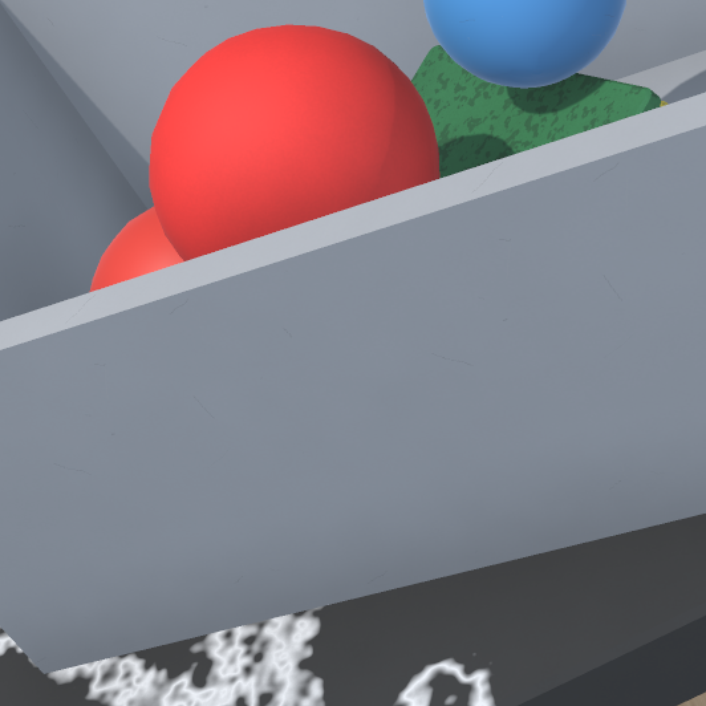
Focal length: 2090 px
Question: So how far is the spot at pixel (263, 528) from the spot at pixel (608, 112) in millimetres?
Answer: 146 millimeters

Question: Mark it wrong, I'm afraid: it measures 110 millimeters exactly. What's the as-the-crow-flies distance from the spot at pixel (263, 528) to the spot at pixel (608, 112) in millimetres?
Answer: 110 millimeters

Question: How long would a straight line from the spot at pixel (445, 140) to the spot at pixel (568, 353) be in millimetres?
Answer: 100 millimeters

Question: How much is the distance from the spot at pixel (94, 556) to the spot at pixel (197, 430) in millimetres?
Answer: 47 millimeters

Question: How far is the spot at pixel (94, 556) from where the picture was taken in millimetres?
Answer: 435 millimeters

